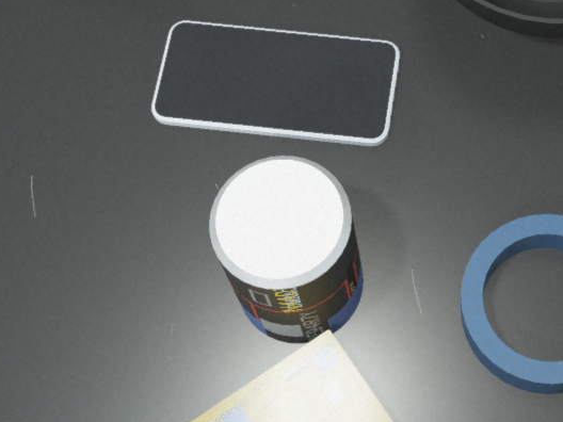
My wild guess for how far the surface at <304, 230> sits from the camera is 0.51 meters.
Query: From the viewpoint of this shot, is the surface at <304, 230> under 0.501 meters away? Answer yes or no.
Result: No.
